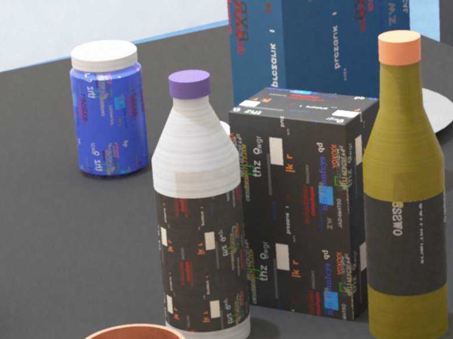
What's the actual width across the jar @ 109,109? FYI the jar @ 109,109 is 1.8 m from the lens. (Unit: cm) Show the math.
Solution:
Distance from the camera ≈ 180.0 cm, as given
Edge pixels: (74, 112), (143, 106)
Size in pixels = √((143 - 74)² + (112 - 106)²) = 69 px
Focal length ≈ 1850 px
True size = distance from the camera · size in pixels / focal length = 180.0 · 69 / 1850 = 6.7 cm
